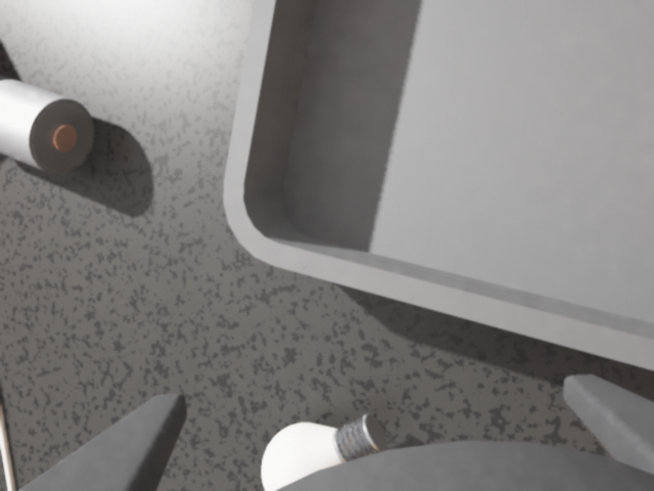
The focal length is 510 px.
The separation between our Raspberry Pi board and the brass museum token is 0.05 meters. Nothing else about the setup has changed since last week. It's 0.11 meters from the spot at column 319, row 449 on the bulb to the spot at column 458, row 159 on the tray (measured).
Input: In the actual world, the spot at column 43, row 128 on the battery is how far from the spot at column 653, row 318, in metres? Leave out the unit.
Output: 0.23
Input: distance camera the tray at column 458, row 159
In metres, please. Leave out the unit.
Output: 0.17
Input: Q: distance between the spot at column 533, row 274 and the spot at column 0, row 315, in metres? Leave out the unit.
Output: 0.25
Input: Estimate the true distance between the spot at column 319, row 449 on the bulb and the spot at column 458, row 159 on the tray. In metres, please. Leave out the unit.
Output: 0.11
